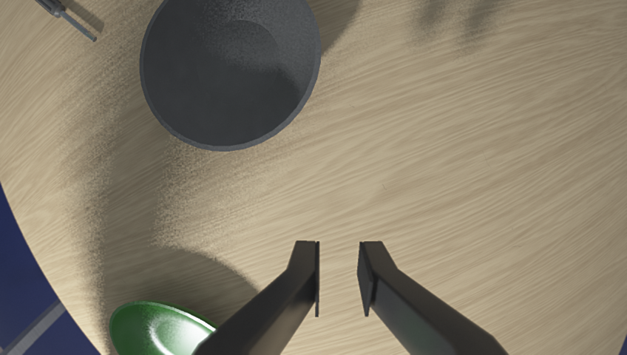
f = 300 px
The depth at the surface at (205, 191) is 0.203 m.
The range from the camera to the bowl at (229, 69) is 0.178 m.
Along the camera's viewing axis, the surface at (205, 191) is 0.203 m out.
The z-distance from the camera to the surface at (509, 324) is 0.235 m.
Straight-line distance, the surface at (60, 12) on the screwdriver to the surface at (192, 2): 0.14 m.
